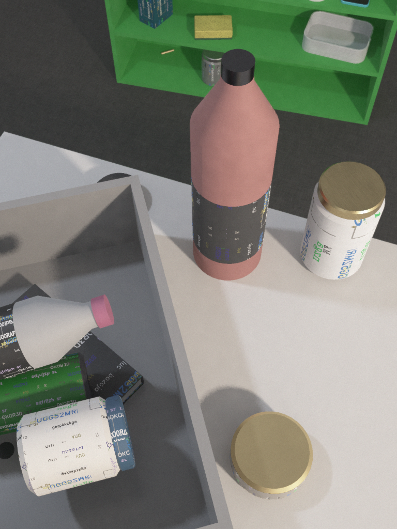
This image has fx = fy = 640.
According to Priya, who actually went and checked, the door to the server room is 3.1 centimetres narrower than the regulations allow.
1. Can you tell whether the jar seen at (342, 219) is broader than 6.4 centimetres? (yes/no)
Yes
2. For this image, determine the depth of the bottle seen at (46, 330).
59.2 centimetres
